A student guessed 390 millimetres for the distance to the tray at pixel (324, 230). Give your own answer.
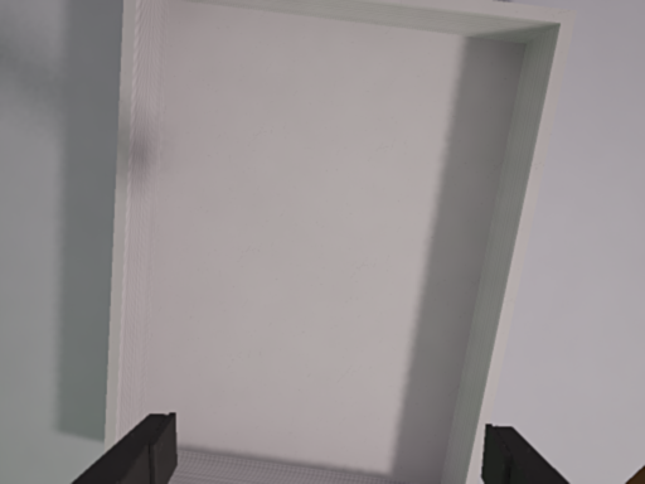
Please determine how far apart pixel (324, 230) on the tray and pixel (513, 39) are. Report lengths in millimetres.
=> 148 mm
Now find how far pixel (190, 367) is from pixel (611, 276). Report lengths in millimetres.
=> 267 mm
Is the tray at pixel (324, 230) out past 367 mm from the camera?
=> no
